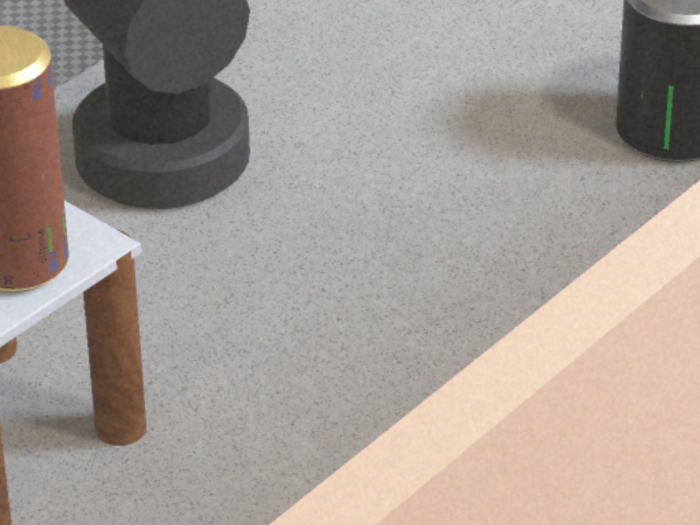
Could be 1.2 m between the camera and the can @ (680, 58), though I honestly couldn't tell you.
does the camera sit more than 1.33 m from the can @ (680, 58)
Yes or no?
yes
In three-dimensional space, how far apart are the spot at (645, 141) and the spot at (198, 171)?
0.28 m
